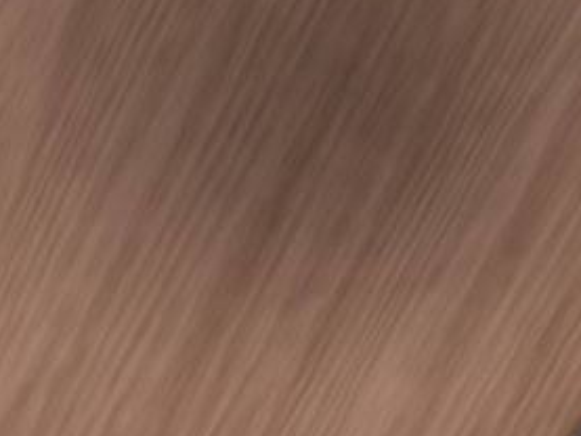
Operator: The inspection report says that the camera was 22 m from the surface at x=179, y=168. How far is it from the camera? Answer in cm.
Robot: That 22 m doesn't fit this picture. I'd estimate 21.7 centimetres.
